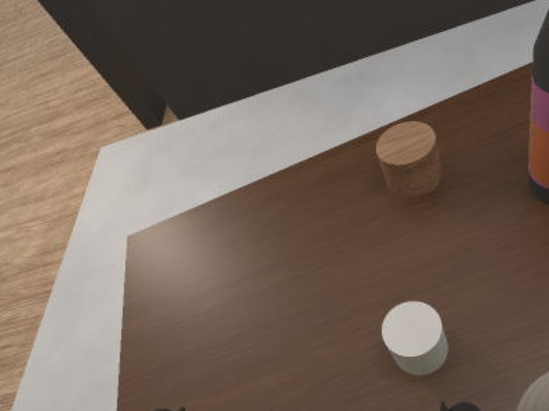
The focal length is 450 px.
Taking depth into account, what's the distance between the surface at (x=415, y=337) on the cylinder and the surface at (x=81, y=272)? 314 mm
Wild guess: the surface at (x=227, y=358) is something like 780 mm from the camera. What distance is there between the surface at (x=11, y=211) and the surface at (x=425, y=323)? 2004 mm
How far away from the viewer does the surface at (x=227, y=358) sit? 298 mm
